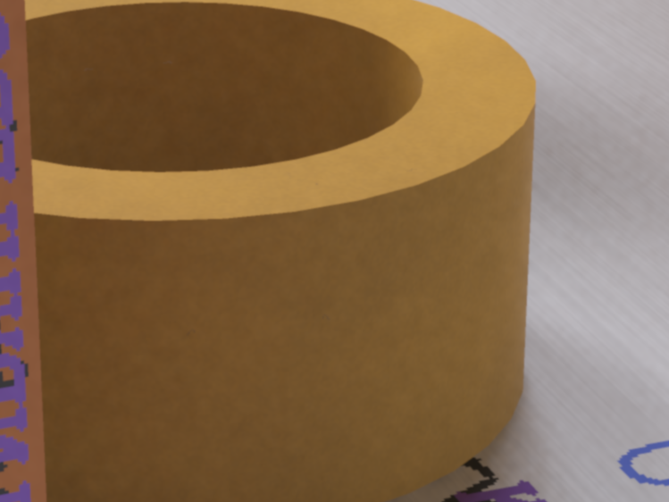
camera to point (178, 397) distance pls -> 33.8 centimetres
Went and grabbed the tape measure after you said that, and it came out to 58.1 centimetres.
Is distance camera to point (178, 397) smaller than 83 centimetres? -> yes
